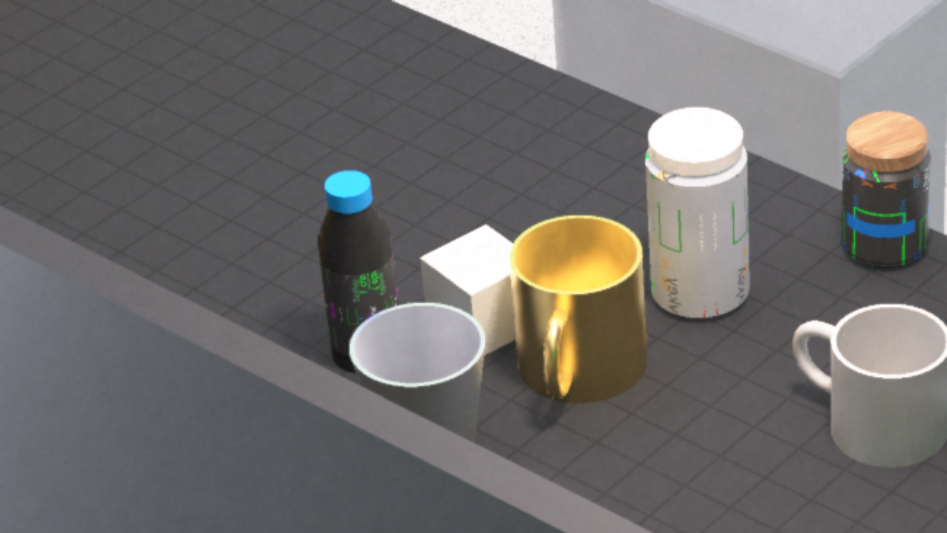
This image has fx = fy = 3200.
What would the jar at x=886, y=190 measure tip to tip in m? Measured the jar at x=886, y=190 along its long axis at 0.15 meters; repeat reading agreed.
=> 0.15 meters
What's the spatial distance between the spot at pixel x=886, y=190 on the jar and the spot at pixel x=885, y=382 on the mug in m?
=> 0.29 meters
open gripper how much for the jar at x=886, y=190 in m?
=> 0.08 meters
